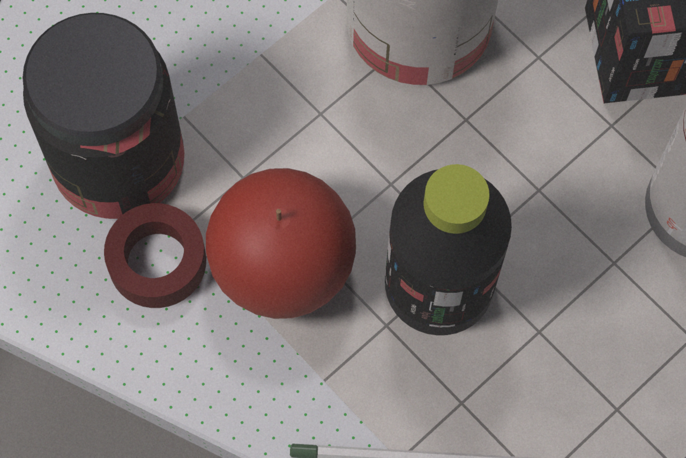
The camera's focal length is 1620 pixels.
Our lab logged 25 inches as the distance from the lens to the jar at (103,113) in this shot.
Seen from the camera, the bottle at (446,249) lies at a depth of 24 inches.
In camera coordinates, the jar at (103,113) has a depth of 25 inches.
